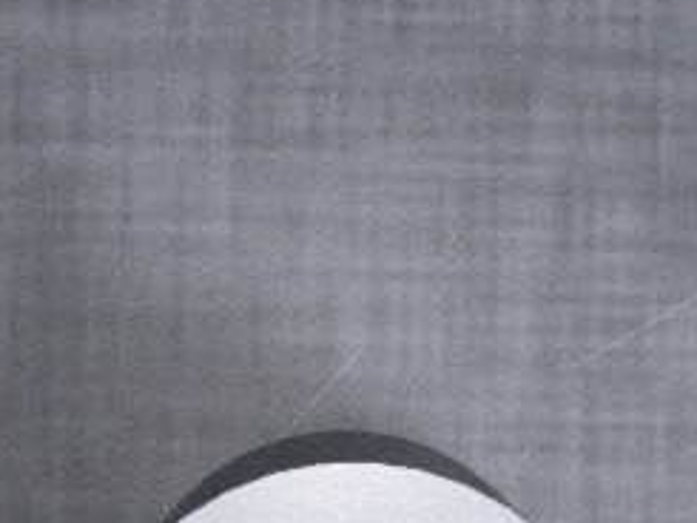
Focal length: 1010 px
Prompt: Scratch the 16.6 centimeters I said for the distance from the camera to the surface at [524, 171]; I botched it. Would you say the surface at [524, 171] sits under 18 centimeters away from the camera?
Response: Nope.

